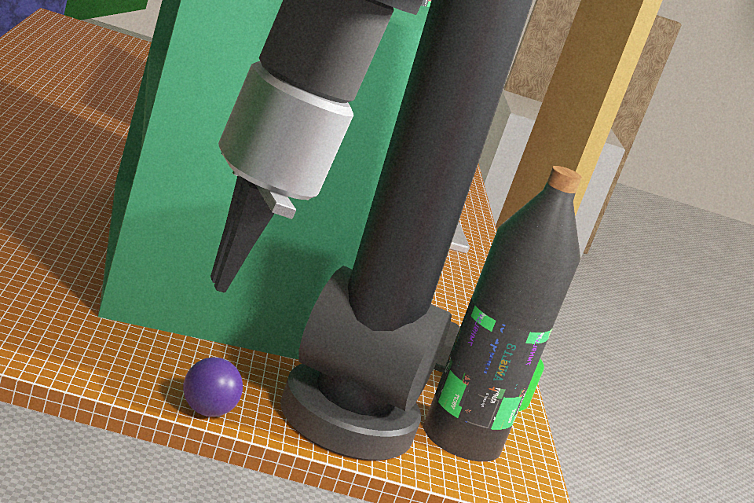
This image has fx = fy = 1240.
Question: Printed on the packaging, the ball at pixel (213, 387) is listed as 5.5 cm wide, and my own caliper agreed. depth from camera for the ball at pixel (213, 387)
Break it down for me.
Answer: Physical size ≈ 5.5 cm (given)
Edge pixels: (184, 386), (242, 386)
Apparent size = 242 - 184 = 58 px
Distance = focal length * physical size / apparent size = 1240 * 5.5 / 58 = 117.6 cm
